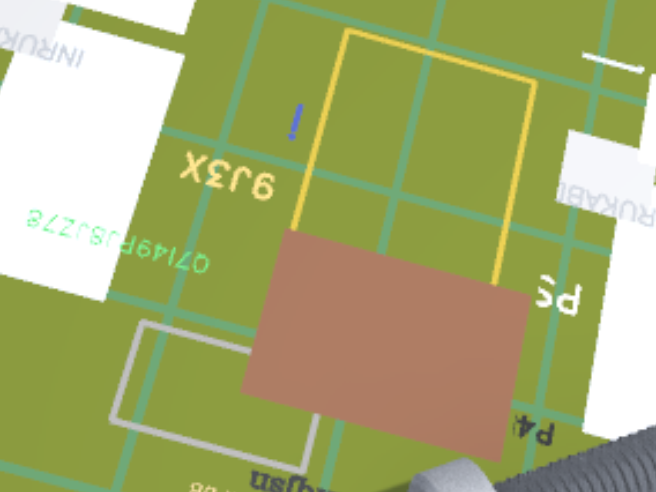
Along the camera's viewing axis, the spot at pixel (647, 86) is 292mm out.
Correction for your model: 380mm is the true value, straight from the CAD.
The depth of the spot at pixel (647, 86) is 380mm.
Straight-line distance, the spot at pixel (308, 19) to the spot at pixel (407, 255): 91mm.
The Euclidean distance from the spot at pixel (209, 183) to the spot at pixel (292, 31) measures 64mm.
